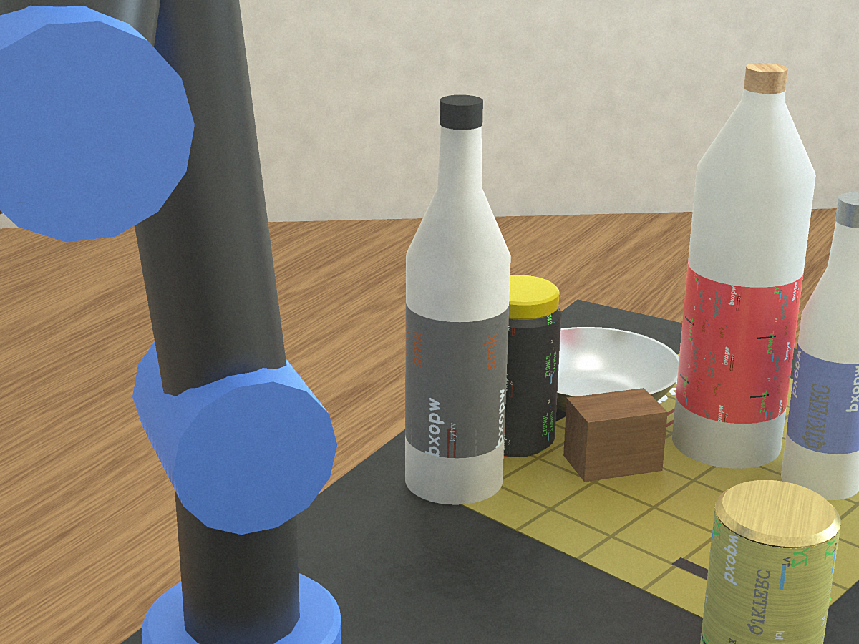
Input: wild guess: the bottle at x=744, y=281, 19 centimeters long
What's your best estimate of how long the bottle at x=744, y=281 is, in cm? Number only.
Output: 32
